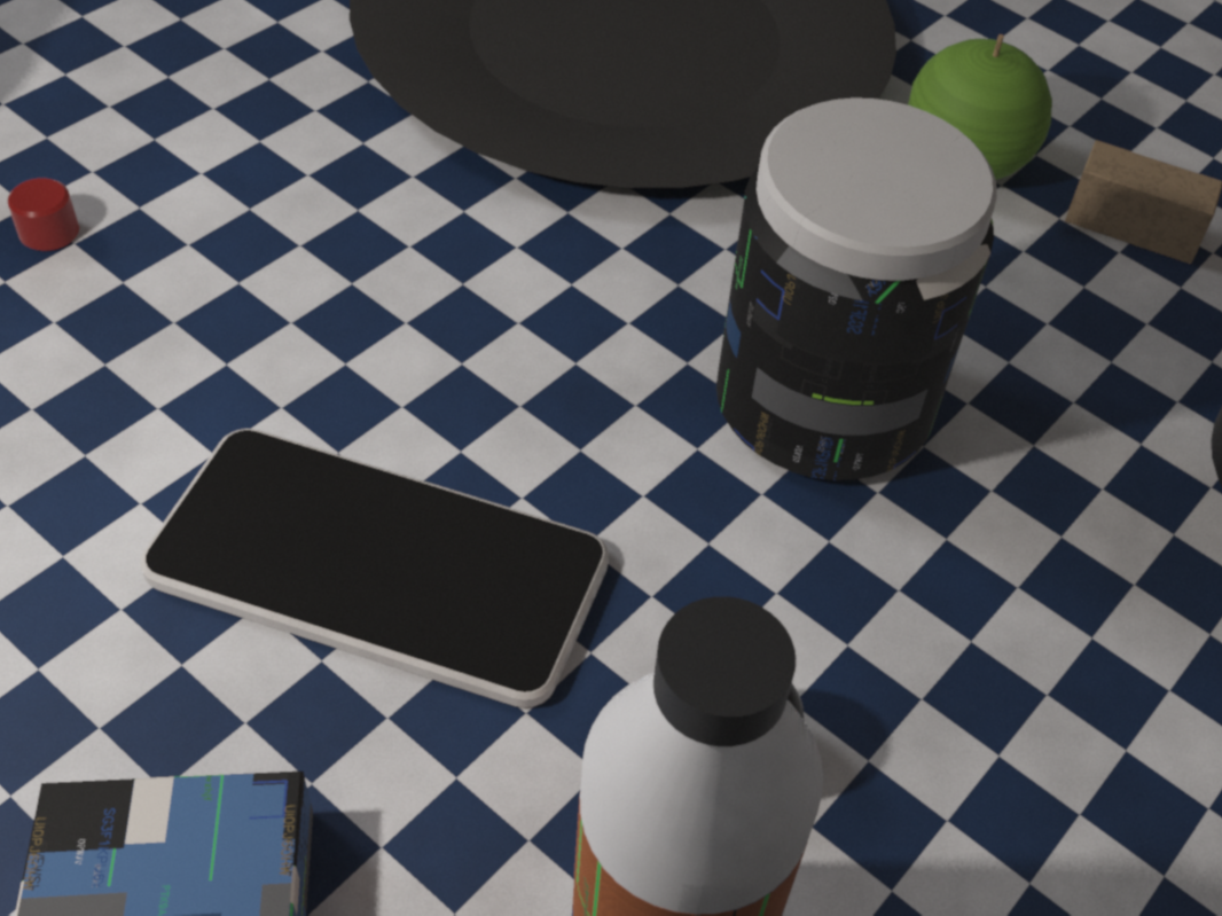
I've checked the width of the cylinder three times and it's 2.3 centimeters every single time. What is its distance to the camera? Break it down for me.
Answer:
Physical span: about 2.3 cm (from the question)
Opposite edges: (15, 223), (73, 204)
Apparent span = sqrt((73 - 15)^2 + (223 - 204)^2) = 61 px
Focal length: about 1470 px
Depth = focal length * physical span / apparent span = 1470 * 2.3 / 61 = 55.4 cm
